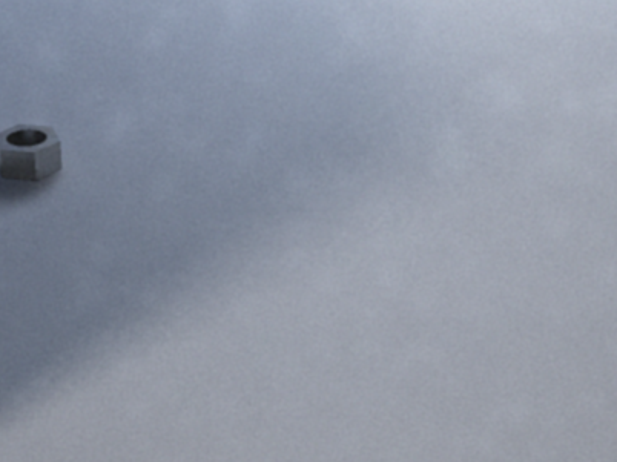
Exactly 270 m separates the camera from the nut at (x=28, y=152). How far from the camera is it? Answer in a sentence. Roughly 268 mm. The 270 m figure must have the wrong number or unit.
